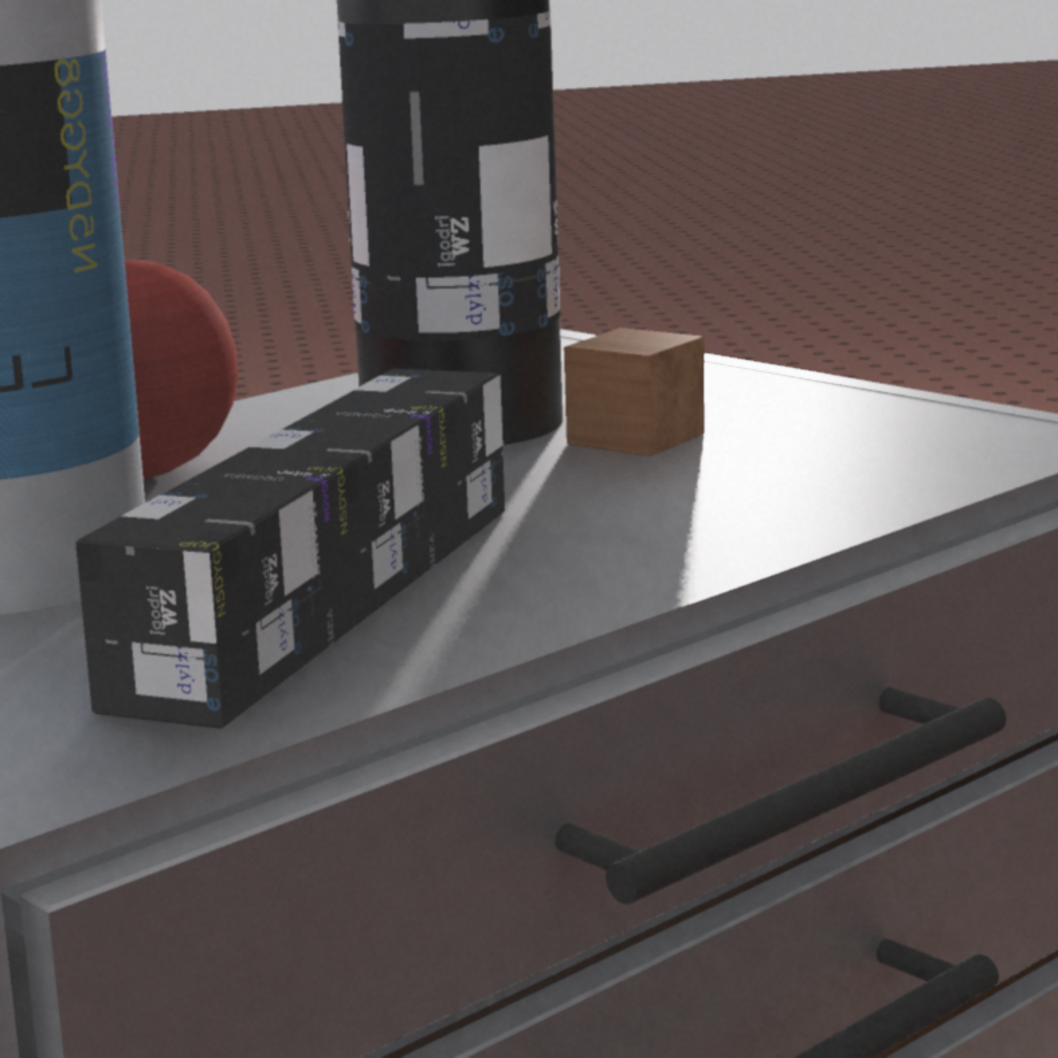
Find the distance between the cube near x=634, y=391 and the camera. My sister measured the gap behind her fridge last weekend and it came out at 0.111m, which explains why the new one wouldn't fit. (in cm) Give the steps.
Real size ≈ 4.9 cm
Opposite edges: (566, 393), (704, 391)
Size in pixels = √((704 - 566)² + (393 - 391)²) = 138 px
Focal length ≈ 2230 px
Depth = focal length · real size / size in pixels = 2230 · 4.9 / 138 = 79.2 cm
